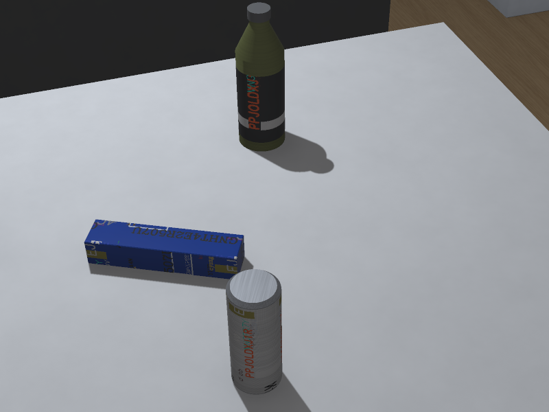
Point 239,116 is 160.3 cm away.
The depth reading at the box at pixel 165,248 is 135.7 cm.
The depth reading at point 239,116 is 160.3 cm.
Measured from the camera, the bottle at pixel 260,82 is 152.9 cm away.
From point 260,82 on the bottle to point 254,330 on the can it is 55.7 cm.
